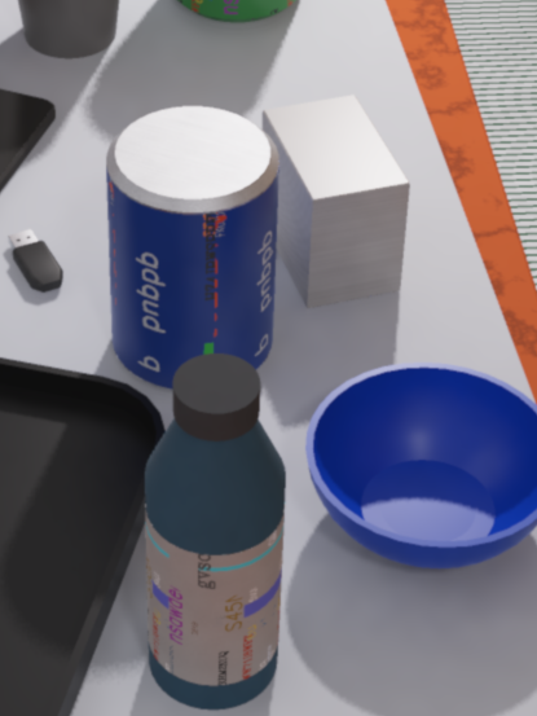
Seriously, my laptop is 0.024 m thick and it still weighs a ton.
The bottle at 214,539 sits 0.67 m from the camera.
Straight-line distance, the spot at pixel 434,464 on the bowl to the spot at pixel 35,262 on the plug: 0.22 m.
